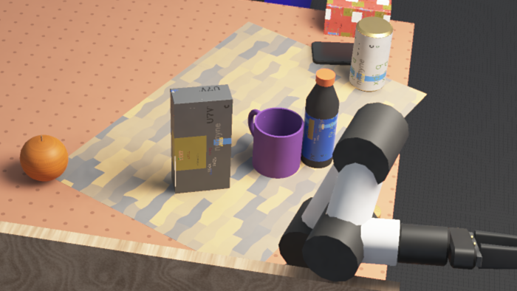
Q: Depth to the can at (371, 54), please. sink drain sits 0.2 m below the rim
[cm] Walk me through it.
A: Real span ≈ 6.4 cm
Edges: (353, 51), (389, 56)
Span in pixels = √((389 - 353)² + (56 - 51)²) = 36 px
Focal length ≈ 1020 px
Depth = focal length · real span / span in pixels = 1020 · 6.4 / 36 = 181.3 cm
